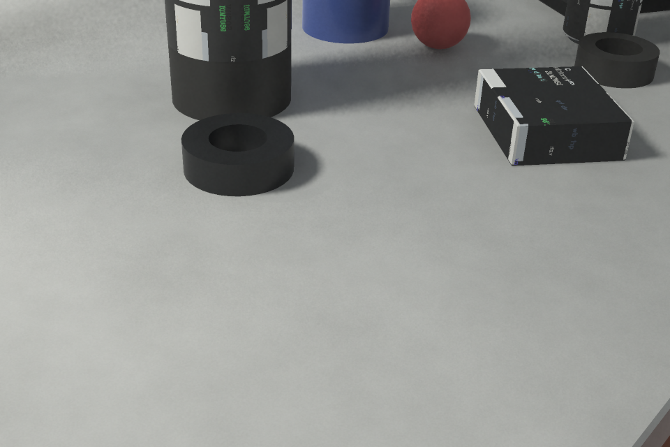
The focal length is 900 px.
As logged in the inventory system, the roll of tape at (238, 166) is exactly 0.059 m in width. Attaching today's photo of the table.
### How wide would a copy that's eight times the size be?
0.472 m

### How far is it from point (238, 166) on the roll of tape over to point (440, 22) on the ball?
0.234 m

